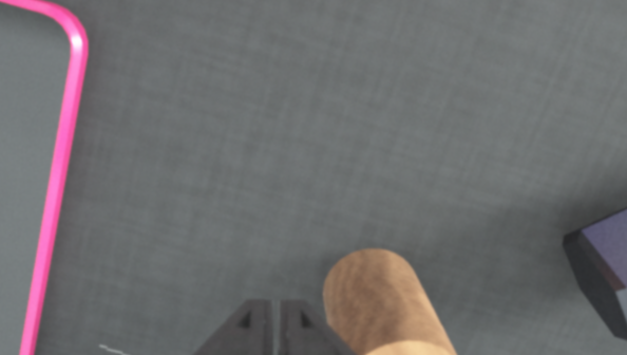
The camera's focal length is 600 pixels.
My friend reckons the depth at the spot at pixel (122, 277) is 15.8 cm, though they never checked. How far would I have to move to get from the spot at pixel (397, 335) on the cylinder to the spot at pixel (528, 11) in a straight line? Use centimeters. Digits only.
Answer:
8.6
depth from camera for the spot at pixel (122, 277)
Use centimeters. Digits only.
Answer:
16.6
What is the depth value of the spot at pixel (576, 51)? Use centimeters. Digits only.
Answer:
15.7
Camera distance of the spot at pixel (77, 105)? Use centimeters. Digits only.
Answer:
14.9
